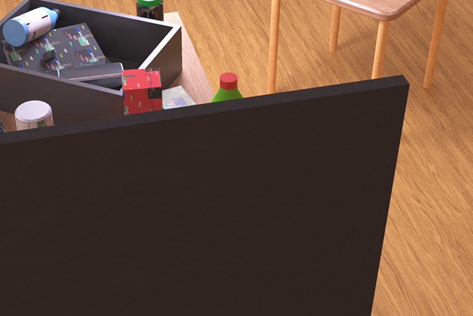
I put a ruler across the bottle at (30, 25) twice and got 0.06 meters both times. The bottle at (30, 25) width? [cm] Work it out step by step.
Physical span ≈ 6.0 cm, as given
Answer: 6.0 cm
